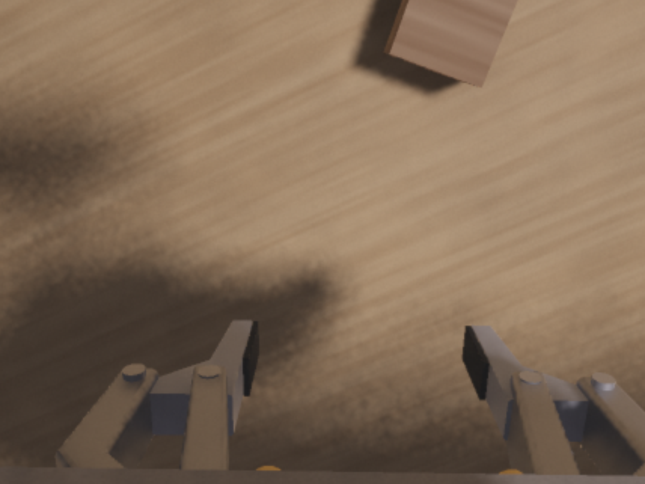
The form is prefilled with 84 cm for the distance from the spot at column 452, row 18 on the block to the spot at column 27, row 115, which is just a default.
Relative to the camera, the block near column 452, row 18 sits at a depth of 20.6 cm.
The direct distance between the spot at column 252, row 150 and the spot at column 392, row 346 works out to 11.1 cm.
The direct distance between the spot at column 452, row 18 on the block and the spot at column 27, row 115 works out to 17.6 cm.
